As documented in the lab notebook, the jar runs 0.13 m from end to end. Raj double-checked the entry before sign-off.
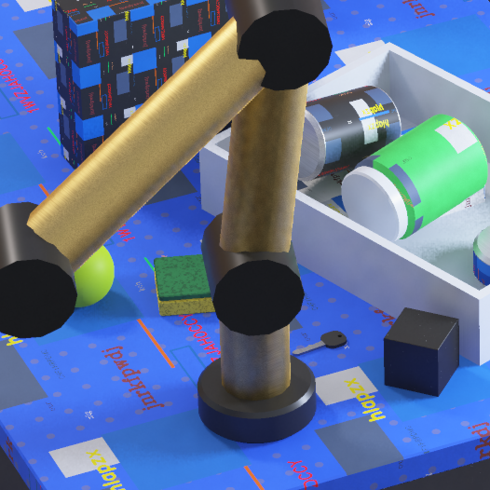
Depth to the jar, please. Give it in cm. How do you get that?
Actual size ≈ 13.0 cm, as given
Endpoints: (352, 219), (477, 140)
Size in the image = √((477 − 352)² + (219 − 140)²) = 148 px
Focal length ≈ 4880 px
Distance from the camera = focal length × actual size ÷ size in the image = 4880 × 13.0 ÷ 148 = 428.6 cm
